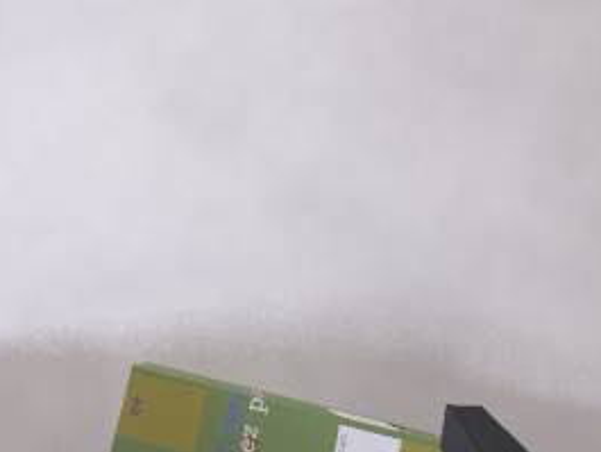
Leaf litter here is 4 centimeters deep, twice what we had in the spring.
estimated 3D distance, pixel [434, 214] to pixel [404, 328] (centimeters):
4
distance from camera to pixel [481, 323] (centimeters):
23
